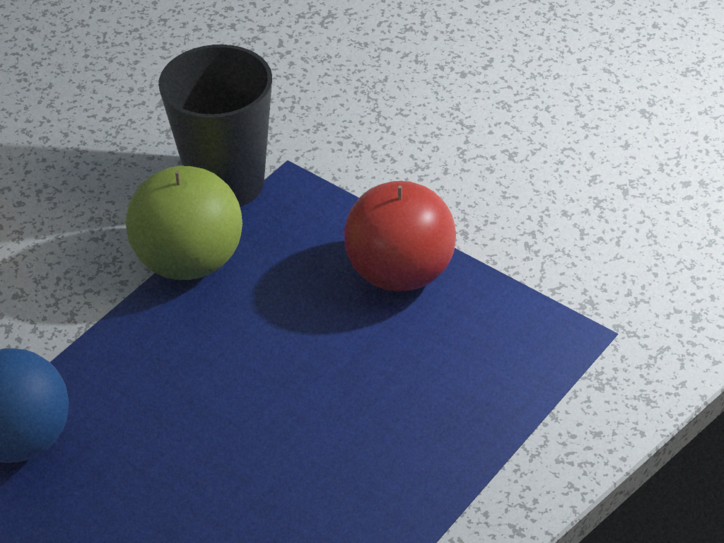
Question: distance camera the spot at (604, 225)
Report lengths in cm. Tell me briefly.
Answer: The spot at (604, 225) sits 106 centimeters from the camera.

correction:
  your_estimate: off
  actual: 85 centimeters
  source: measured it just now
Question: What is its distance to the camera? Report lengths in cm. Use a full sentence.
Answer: Relative to the camera, the spot at (604, 225) sits at a depth of 85 centimeters.

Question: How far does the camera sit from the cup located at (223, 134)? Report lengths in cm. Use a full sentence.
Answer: The camera depth at the cup located at (223, 134) is 81 centimeters.

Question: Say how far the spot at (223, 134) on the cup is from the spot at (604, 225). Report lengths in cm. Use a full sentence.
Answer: Measured in 3D, the distance from the spot at (223, 134) on the cup to the spot at (604, 225) is 21 centimeters.

